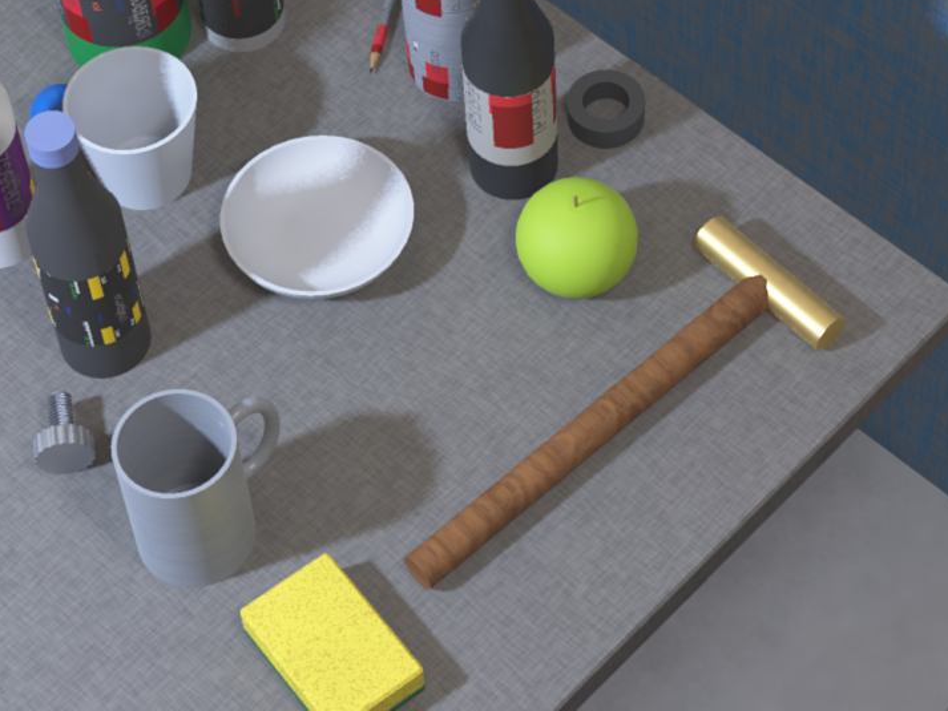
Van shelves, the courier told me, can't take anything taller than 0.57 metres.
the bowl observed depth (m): 1.98
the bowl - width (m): 0.13
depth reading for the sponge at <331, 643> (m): 1.77
